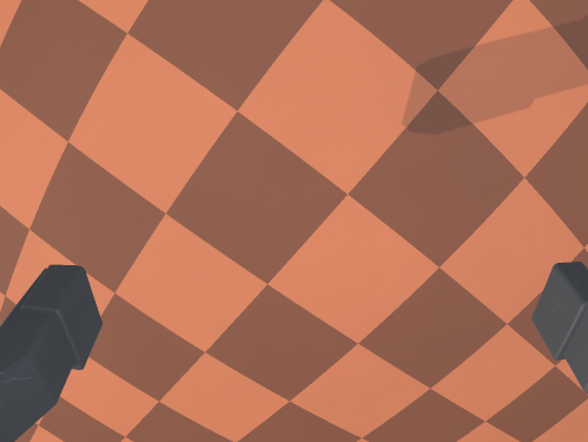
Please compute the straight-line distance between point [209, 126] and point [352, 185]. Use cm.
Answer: 4.6cm.
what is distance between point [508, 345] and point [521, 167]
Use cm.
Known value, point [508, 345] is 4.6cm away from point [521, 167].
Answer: 4.6cm.
